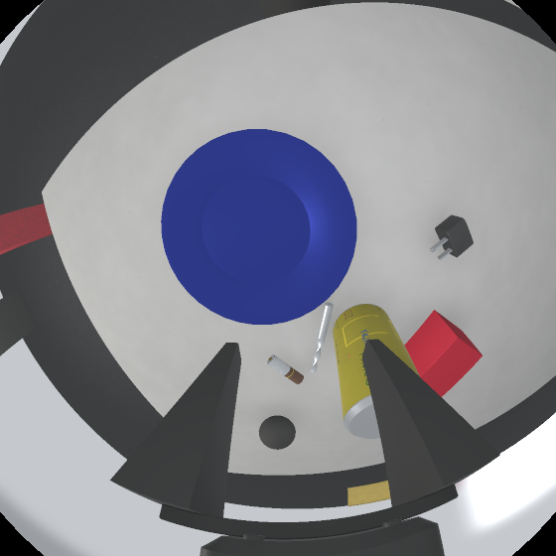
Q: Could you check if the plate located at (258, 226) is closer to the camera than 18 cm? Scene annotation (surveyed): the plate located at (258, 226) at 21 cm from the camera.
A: no
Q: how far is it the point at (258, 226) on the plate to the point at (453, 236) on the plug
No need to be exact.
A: 19 cm
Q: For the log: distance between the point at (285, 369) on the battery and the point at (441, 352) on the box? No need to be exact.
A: 18 cm
